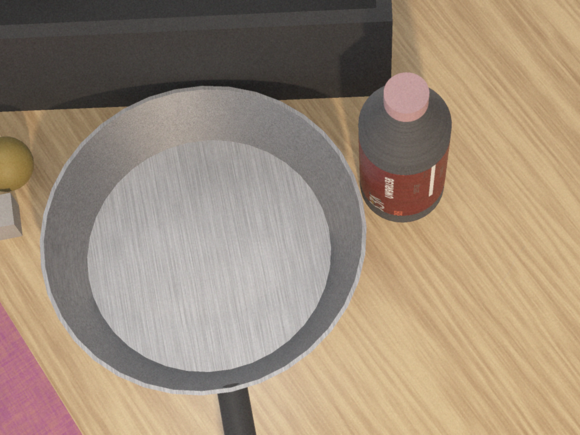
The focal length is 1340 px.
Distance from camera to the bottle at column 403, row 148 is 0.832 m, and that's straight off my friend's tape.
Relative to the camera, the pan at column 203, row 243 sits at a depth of 0.934 m.
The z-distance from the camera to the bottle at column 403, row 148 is 0.832 m.
